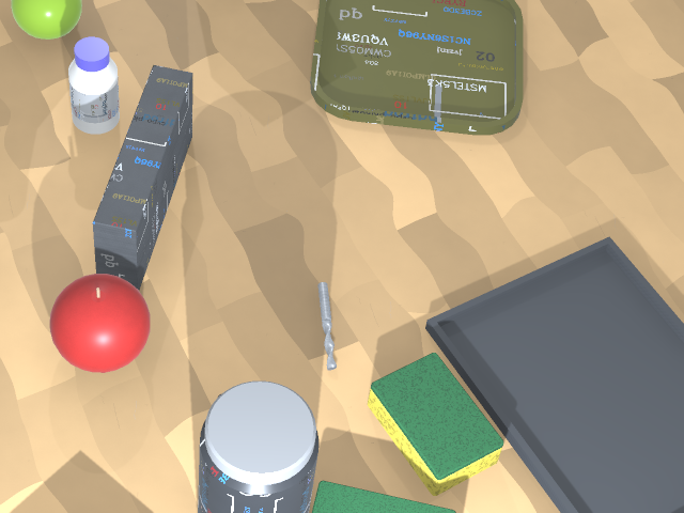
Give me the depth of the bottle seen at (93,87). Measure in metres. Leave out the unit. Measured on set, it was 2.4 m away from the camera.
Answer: 2.4
